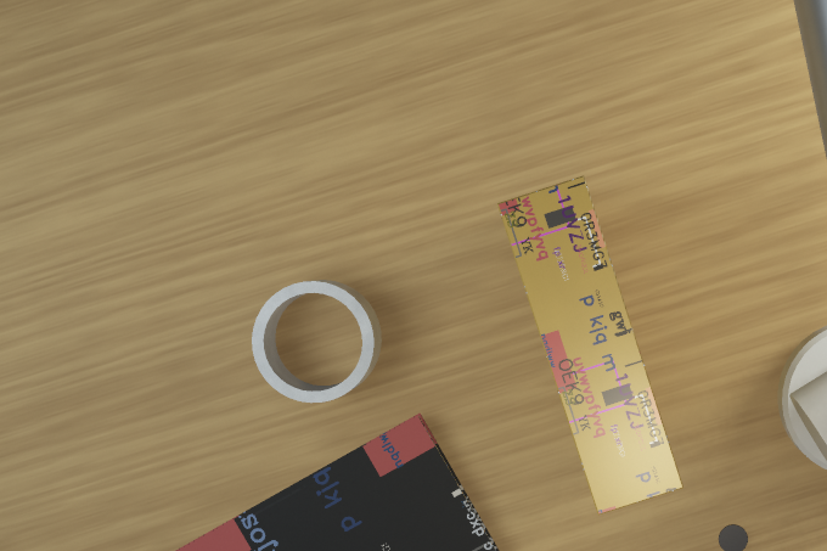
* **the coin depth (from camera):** 1.25 m
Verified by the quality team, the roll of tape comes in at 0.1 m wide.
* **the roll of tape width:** 0.1 m
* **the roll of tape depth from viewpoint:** 1.23 m
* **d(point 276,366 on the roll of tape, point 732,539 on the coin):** 0.39 m
